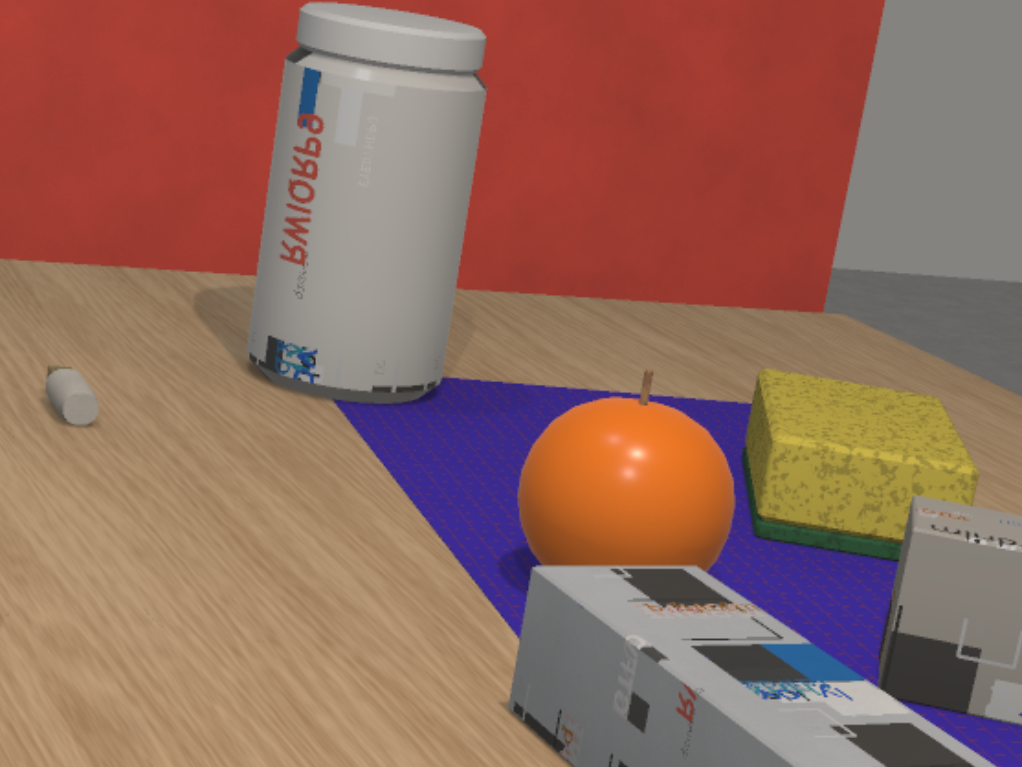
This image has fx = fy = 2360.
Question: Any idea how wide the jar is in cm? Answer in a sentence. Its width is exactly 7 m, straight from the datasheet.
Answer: About 7 cm, going by the photo. Is 7 m a typo?

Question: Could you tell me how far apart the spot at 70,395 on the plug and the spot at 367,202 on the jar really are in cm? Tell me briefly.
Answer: About 14 cm apart.

